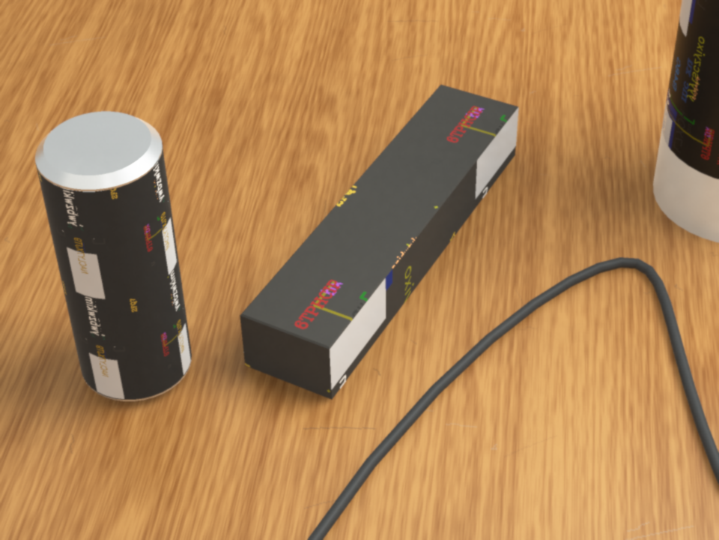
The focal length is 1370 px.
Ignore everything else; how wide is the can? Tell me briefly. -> roughly 5.1 cm
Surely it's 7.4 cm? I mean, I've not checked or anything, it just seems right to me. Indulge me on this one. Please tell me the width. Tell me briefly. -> 5.1 cm, roughly.
